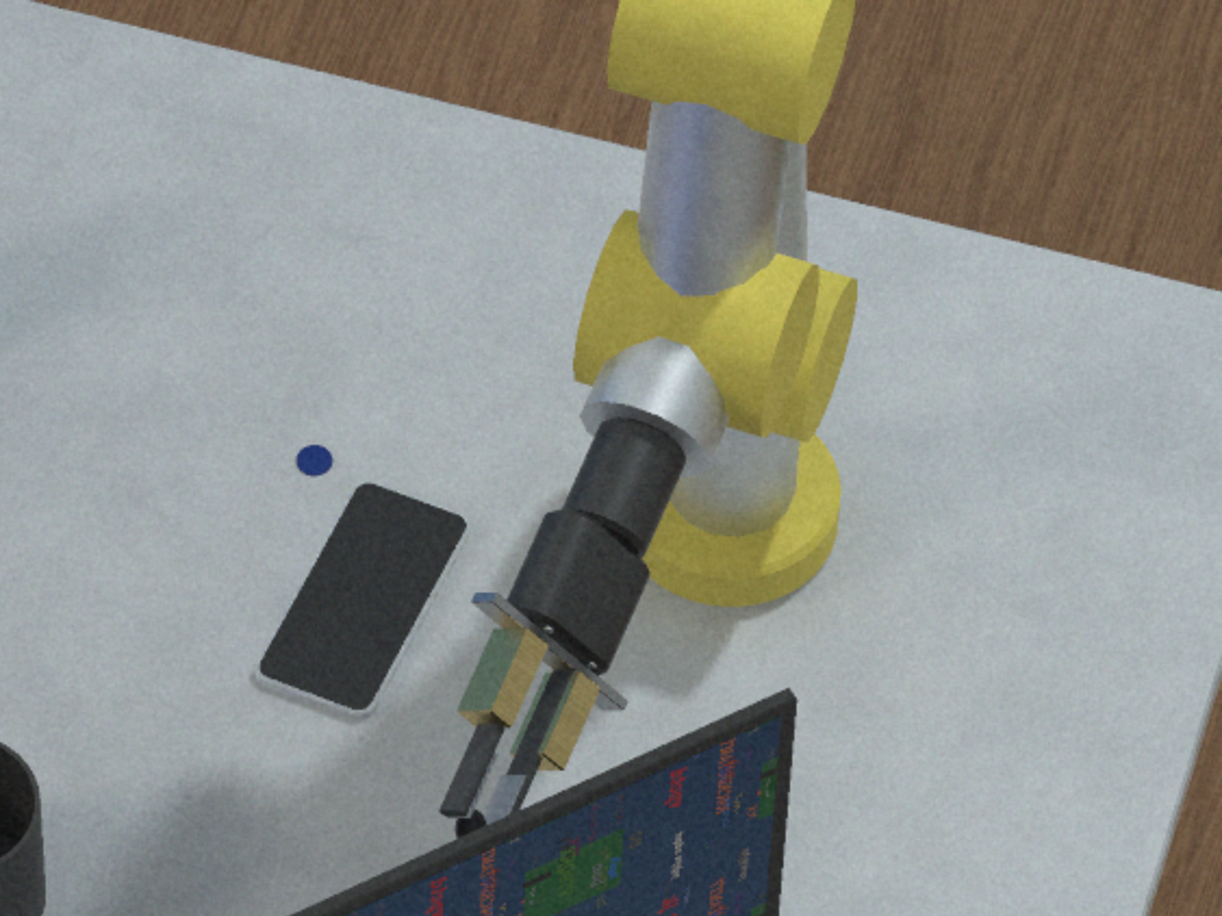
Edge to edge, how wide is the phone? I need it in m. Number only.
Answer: 0.07
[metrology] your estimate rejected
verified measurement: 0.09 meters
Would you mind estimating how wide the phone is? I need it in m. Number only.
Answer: 0.09
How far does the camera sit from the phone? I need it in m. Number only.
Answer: 5.58
